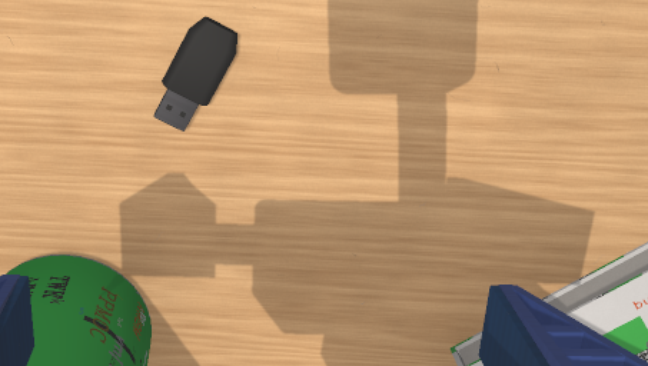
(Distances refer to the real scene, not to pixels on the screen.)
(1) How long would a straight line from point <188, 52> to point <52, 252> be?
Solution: Looks like 9.7 cm.
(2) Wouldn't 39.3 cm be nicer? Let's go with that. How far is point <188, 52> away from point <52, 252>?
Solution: About 9.7 cm, straight-line.
